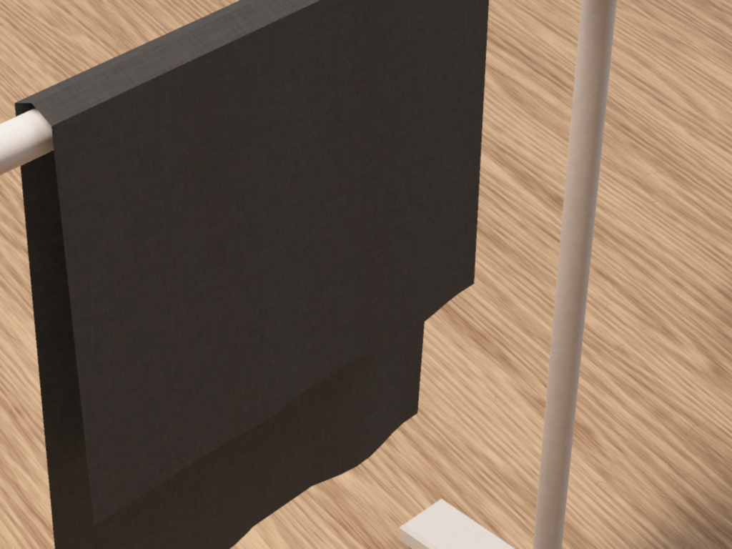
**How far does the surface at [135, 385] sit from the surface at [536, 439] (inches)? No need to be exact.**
18 inches

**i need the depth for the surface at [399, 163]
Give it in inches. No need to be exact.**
29 inches

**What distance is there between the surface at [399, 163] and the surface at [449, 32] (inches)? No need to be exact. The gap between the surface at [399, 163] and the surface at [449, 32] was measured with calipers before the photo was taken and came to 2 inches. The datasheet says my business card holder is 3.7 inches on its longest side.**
2 inches

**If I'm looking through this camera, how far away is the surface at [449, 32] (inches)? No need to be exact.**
30 inches

